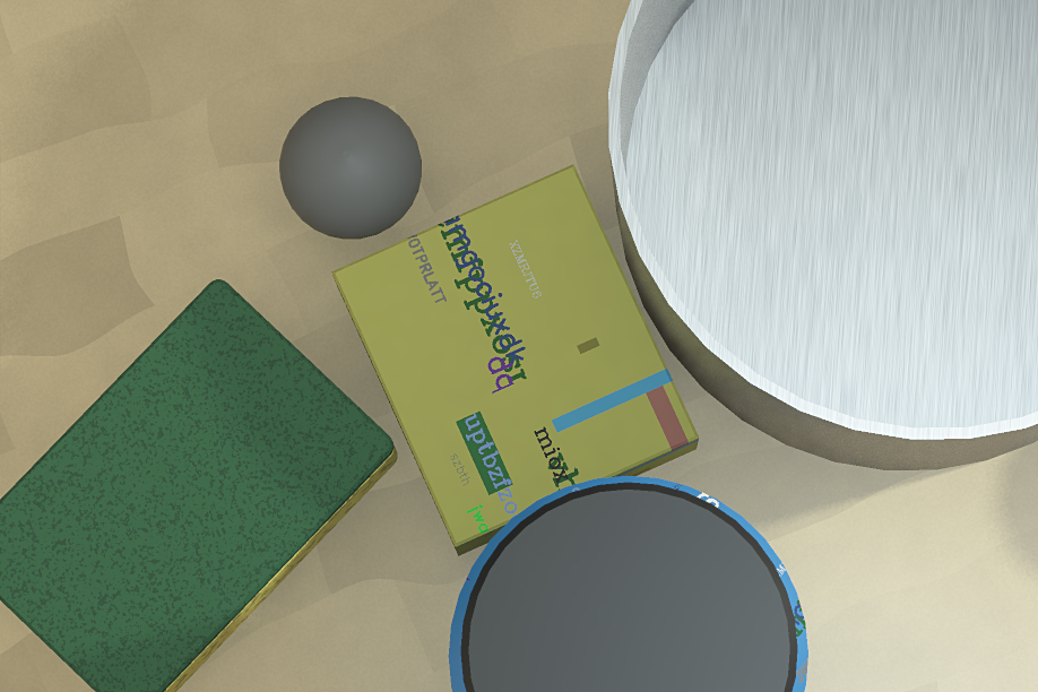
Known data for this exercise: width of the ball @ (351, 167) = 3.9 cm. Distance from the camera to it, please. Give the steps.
Real size ~ 3.9 cm (your figure)
Edge pixels: (287, 199), (413, 136)
Apparent size = sqrt((413 - 287)**2 + (199 - 136)**2) = 141 px
Focal length ~ 4030 px
Distance from the camera = focal length * real size / apparent size = 4030 * 3.9 / 141 = 111.5 cm
